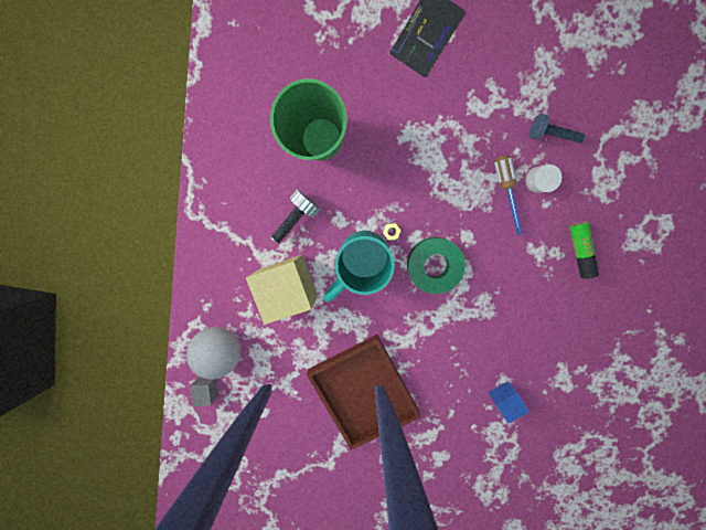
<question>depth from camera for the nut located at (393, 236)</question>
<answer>roughly 474 mm</answer>
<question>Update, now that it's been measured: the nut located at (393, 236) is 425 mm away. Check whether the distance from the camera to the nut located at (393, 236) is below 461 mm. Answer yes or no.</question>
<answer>yes</answer>
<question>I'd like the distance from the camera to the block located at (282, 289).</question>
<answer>roughly 393 mm</answer>
